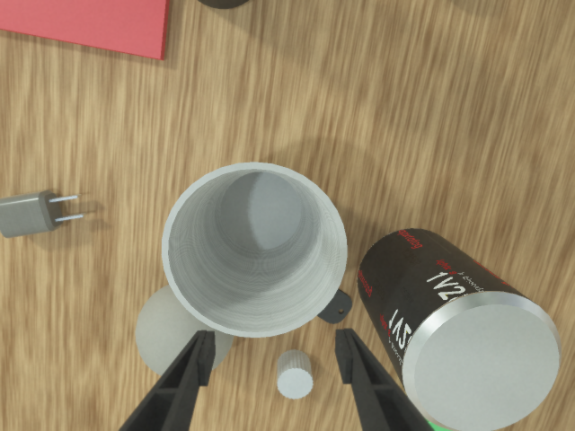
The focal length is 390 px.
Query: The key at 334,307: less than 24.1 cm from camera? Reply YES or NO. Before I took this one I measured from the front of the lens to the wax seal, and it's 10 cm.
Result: NO
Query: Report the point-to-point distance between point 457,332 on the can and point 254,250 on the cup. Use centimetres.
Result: 14
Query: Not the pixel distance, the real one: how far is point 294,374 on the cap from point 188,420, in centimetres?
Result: 19.7
